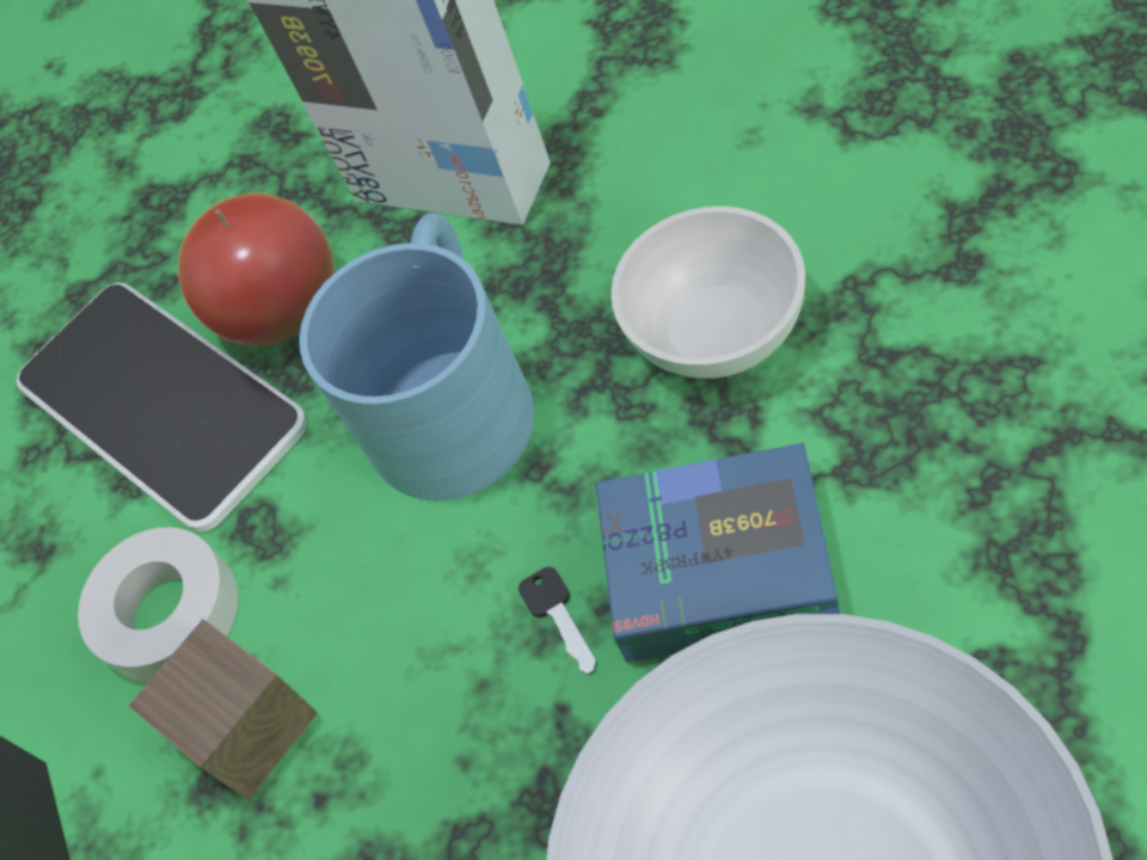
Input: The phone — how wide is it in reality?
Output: 0.074 m.
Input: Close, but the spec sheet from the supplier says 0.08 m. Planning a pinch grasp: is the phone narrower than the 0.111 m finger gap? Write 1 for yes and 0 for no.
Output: 1
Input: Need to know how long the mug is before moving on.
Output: 0.12 m.
